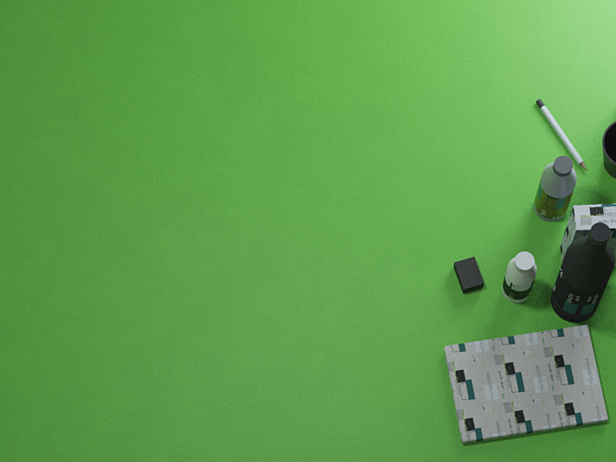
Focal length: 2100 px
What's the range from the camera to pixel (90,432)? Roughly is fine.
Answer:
3.3 m
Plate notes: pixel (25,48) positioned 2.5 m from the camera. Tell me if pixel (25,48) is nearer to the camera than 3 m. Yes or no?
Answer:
yes
